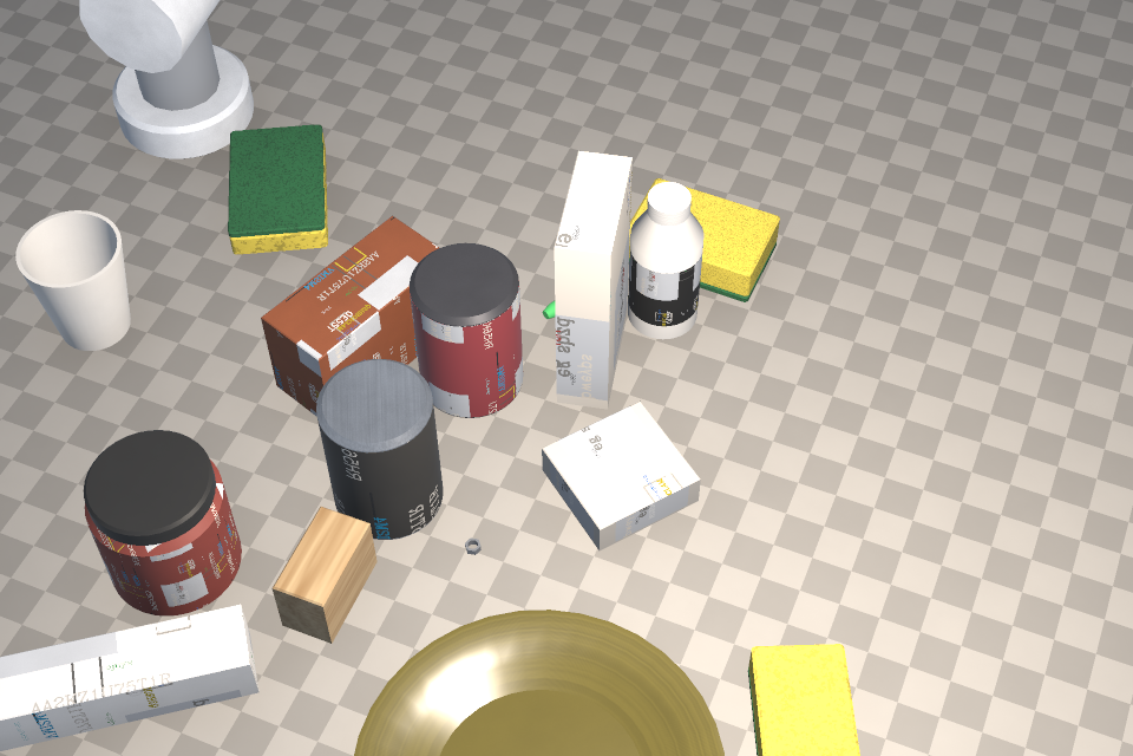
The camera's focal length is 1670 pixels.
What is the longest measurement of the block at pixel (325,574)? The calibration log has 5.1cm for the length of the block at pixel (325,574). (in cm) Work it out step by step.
Actual span ≈ 5.1 cm (your figure)
Answer: 5.1 cm
